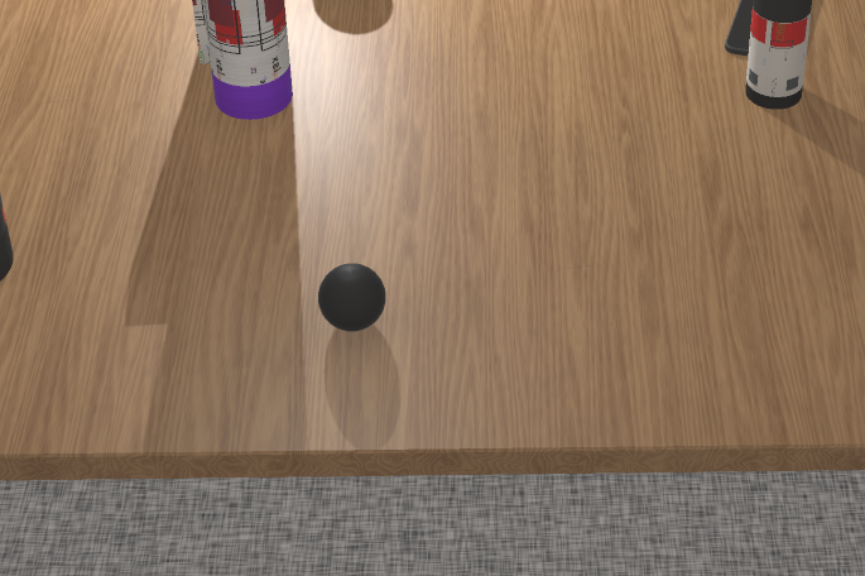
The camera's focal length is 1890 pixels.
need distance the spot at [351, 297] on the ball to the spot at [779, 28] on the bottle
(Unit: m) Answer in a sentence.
The direct distance between the spot at [351, 297] on the ball and the spot at [779, 28] on the bottle works out to 0.5 metres.

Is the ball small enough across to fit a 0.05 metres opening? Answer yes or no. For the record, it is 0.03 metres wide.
Yes.

